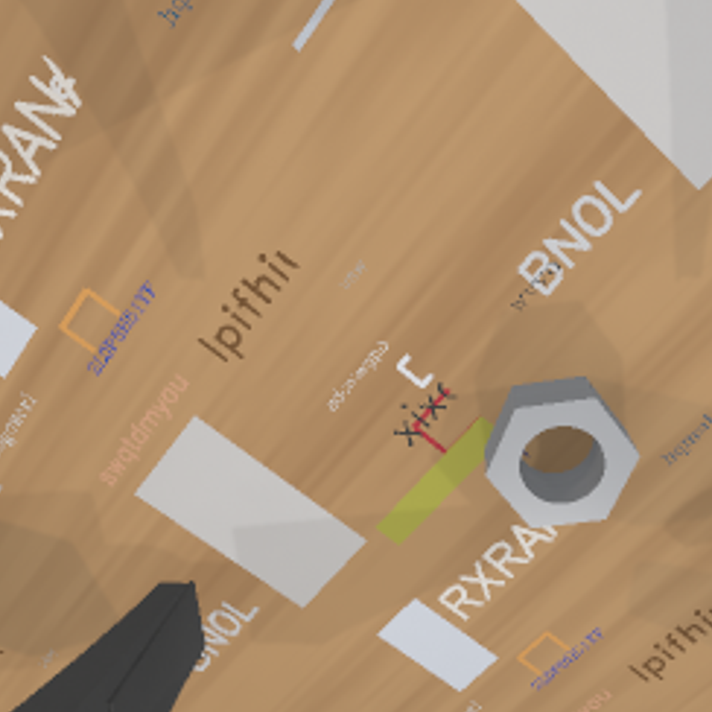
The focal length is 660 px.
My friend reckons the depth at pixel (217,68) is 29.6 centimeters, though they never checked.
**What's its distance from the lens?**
Approx. 15.7 centimeters

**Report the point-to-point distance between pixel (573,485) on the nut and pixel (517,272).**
Approx. 5.5 centimeters

